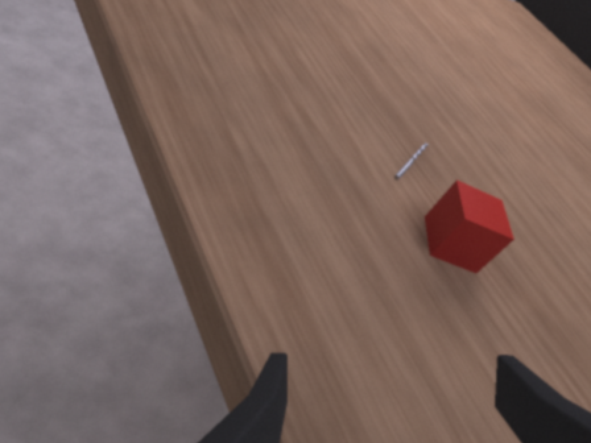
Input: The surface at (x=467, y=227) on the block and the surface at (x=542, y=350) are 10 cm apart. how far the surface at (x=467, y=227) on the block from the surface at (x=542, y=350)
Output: 10 cm
